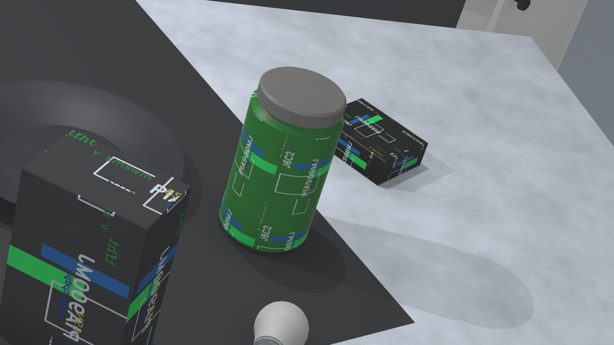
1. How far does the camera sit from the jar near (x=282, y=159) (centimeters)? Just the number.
96.9
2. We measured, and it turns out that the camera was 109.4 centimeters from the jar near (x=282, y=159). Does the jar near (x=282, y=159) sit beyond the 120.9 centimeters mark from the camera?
nope
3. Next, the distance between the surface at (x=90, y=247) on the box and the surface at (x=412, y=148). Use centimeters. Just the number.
51.3
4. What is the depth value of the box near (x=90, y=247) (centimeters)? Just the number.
90.3
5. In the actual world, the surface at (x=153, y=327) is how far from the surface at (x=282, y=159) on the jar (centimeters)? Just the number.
19.7
